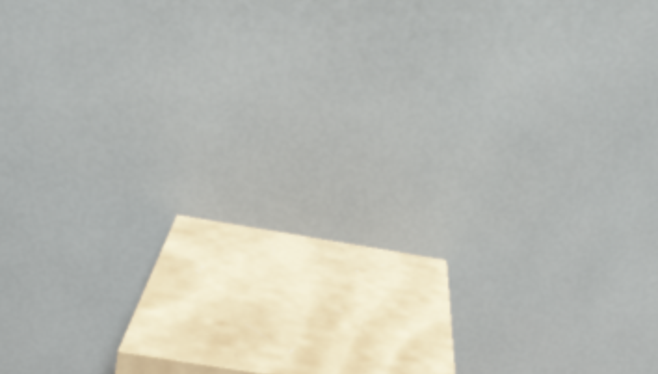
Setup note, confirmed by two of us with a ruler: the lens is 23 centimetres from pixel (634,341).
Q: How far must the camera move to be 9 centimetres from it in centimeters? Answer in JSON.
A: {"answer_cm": 14}
